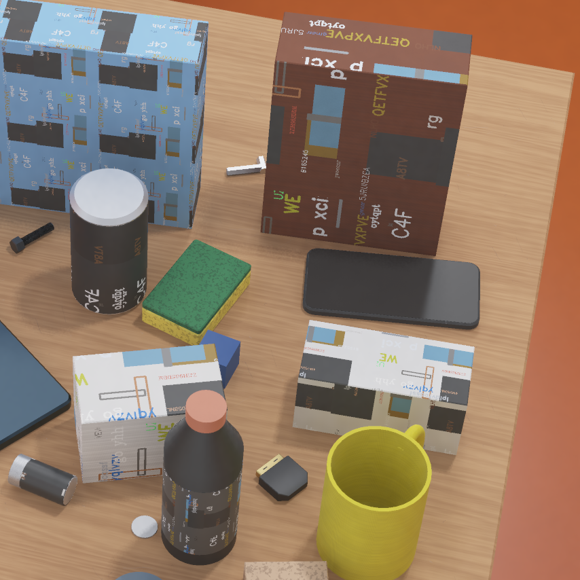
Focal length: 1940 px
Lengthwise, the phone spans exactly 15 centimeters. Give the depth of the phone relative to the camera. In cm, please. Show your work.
Real span ≈ 15.0 cm, as given
Edges: (304, 280), (479, 297)
Span in the image = √((479 − 304)² + (297 − 280)²) = 176 px
Depth = focal length × real span / span in the image = 1940 × 15.0 / 176 = 165.3 cm
